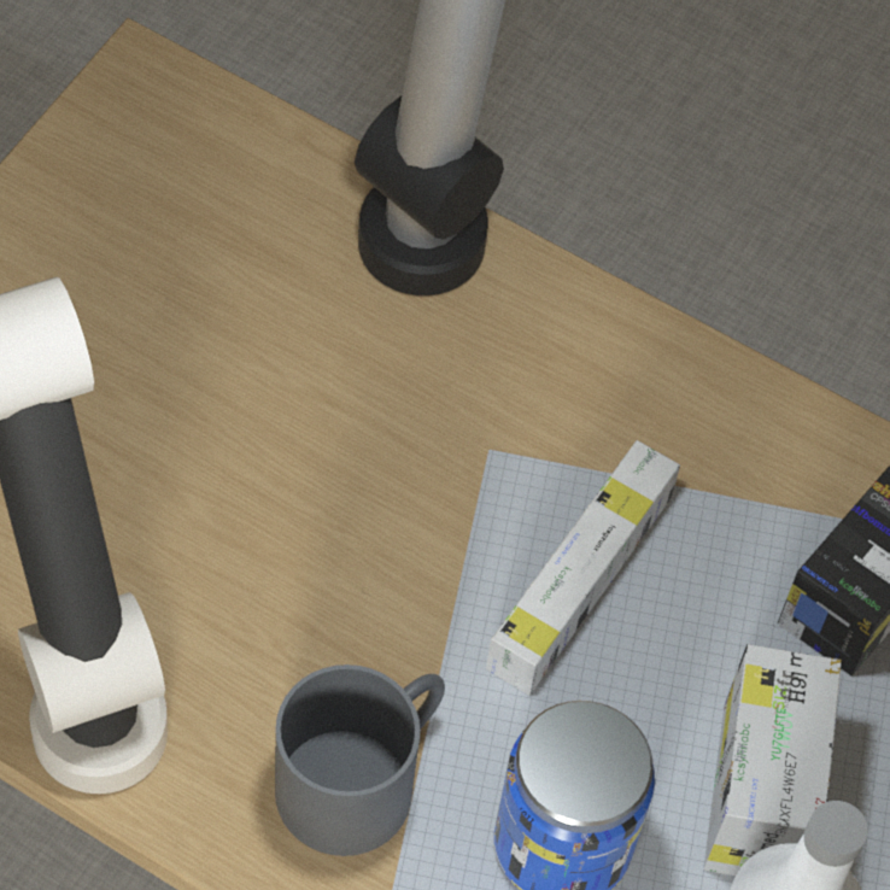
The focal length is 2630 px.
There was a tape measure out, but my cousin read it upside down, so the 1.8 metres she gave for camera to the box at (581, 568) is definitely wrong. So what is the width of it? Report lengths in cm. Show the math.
Depth ≈ 172.2 cm
Endpoints: (557, 548), (608, 585)
Span in the image = √((608 - 557)² + (585 - 548)²) = 63 px
True span = depth · span in the image / focal length = 172.2 · 63 / 2630 = 4.1 cm
